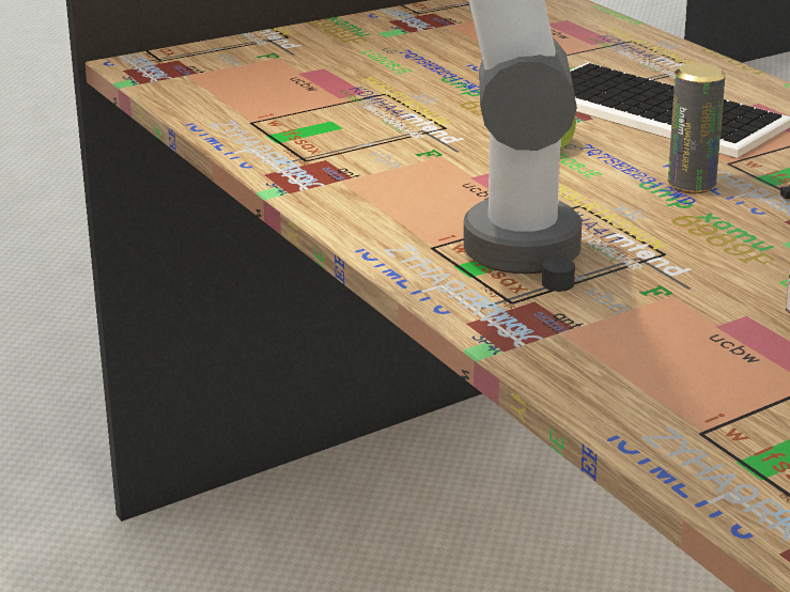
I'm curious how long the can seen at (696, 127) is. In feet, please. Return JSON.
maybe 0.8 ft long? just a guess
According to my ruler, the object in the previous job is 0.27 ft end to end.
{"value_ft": 0.5}
